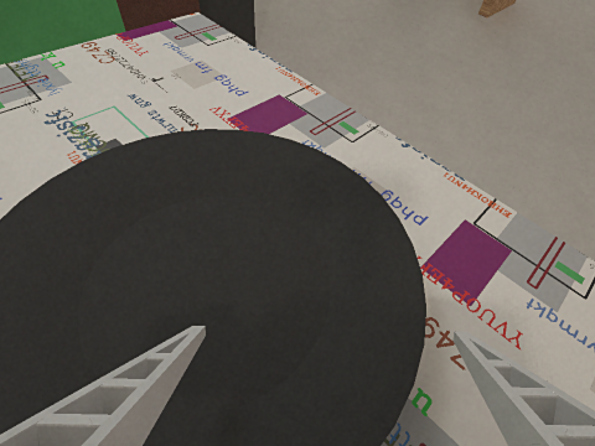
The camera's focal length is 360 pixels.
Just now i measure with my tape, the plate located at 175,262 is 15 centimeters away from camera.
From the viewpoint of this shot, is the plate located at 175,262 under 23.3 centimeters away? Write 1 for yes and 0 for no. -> 1
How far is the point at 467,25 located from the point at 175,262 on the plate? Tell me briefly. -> Straight line: 179.8 centimeters.
